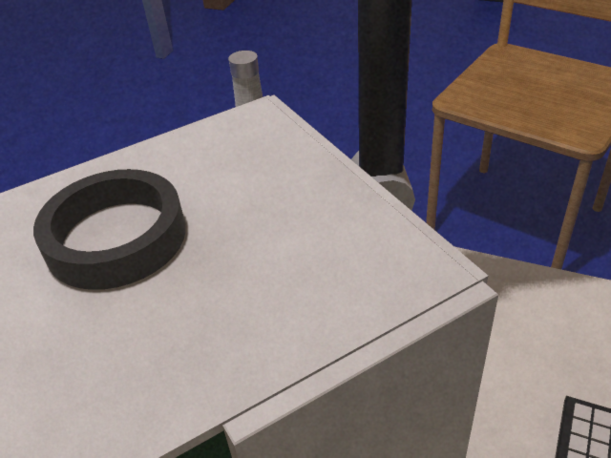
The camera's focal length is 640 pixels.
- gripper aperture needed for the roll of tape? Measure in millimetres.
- 94 millimetres
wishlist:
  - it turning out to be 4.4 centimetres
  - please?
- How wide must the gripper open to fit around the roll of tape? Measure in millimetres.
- 94 millimetres
